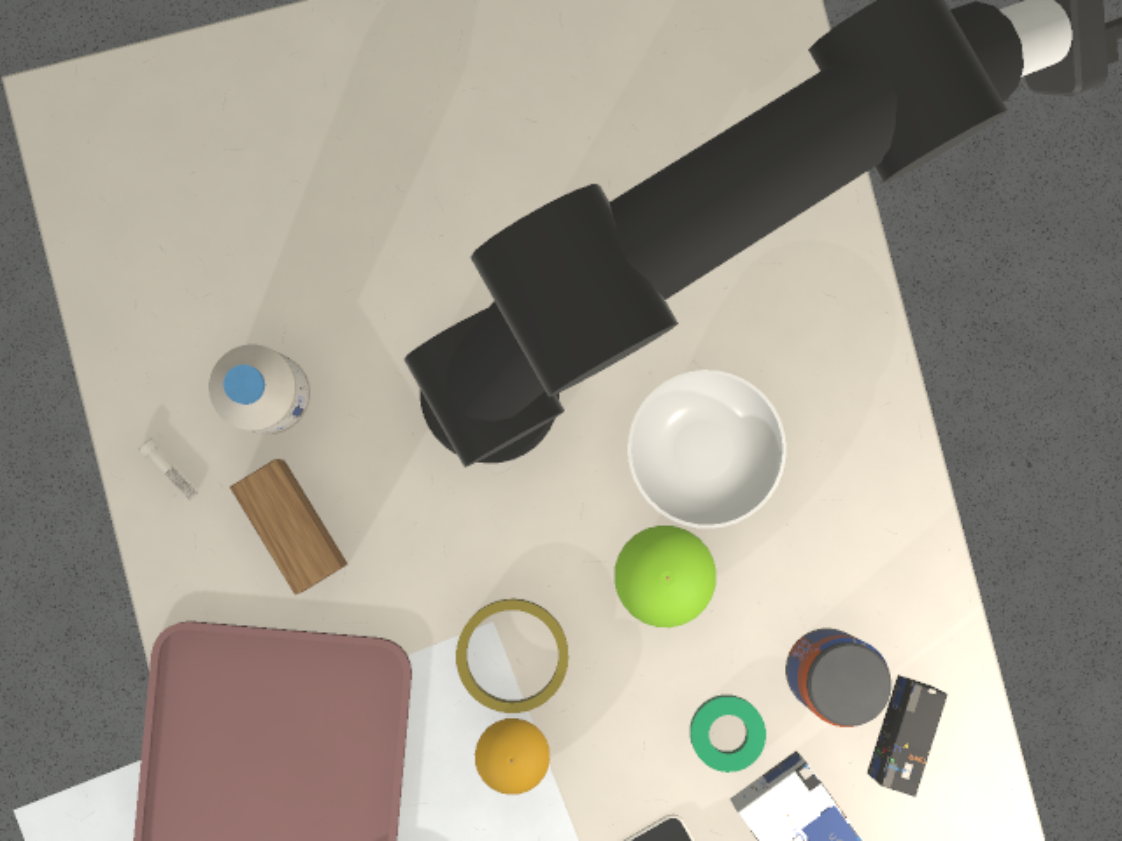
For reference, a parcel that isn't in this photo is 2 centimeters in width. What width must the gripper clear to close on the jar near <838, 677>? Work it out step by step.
Distance from the camera ≈ 151.6 cm
Edges: (819, 716), (858, 637)
Size in pixels = √((858 - 819)² + (716 - 637)²) = 88 px
Focal length ≈ 1990 px
True size = distance from the camera × size in pixels / focal length = 151.6 × 88 / 1990 = 6.7 cm
